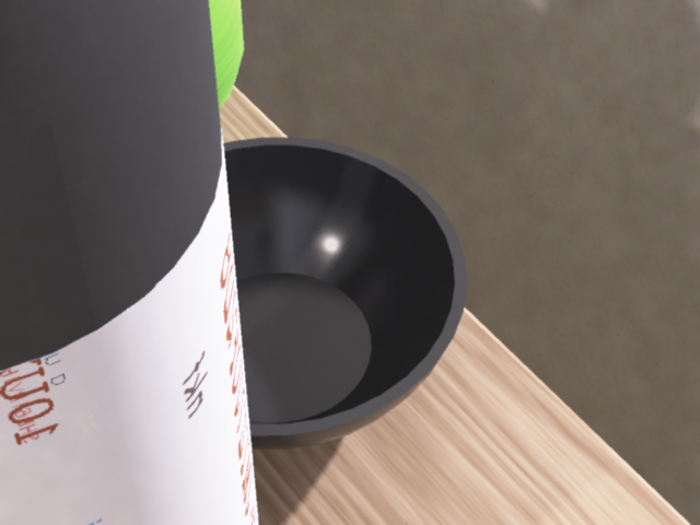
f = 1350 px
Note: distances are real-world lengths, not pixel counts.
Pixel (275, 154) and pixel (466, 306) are 68.1 centimeters apart.
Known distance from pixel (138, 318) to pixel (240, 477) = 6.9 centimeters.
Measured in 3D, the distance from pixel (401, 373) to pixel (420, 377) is 2.4 centimeters.
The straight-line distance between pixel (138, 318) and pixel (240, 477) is 6.9 centimeters.
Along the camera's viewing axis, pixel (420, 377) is 30.8 centimeters out.
